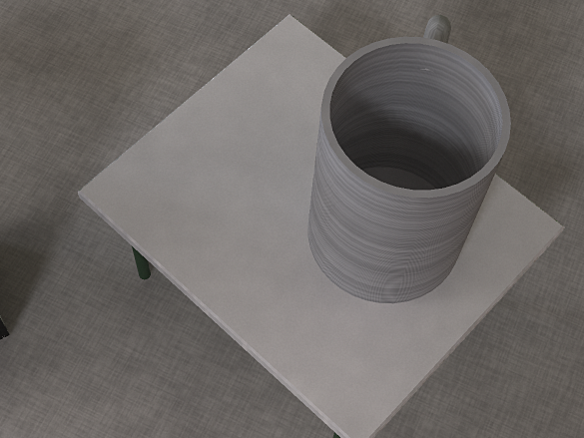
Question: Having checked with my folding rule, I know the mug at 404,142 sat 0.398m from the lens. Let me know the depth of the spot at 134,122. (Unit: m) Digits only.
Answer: 0.521

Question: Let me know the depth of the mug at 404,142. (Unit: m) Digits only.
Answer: 0.398

